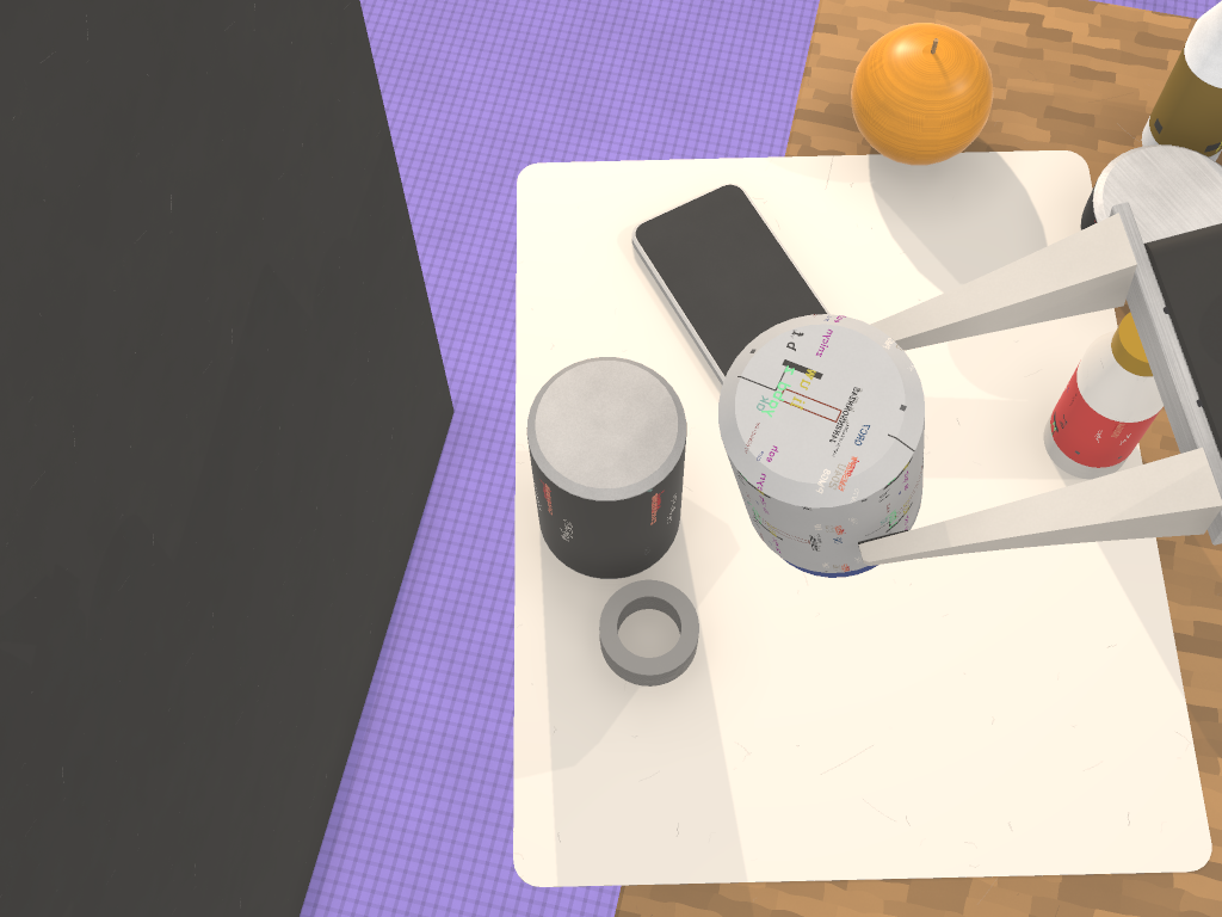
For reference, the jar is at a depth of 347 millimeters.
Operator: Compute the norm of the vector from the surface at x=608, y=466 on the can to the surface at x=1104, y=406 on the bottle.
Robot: 179 millimeters
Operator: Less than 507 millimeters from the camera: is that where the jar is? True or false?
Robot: True
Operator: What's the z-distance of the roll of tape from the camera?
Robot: 566 millimeters
